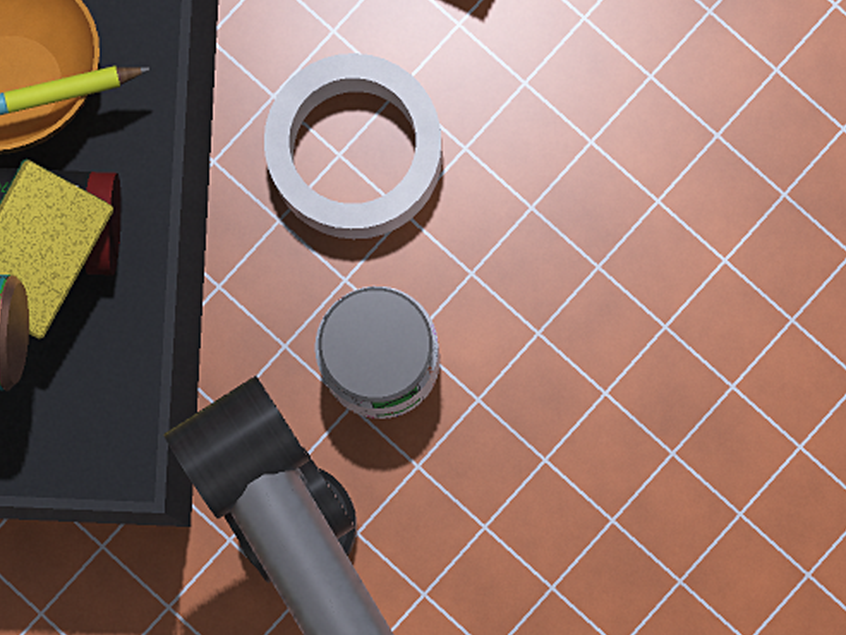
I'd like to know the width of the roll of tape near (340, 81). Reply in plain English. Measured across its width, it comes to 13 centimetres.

13 centimetres

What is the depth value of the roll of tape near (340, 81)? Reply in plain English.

That's 254 centimetres.

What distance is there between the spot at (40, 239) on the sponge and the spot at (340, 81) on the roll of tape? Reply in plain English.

I get 26 centimetres.

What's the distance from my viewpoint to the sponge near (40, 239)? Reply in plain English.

It's 246 centimetres away.

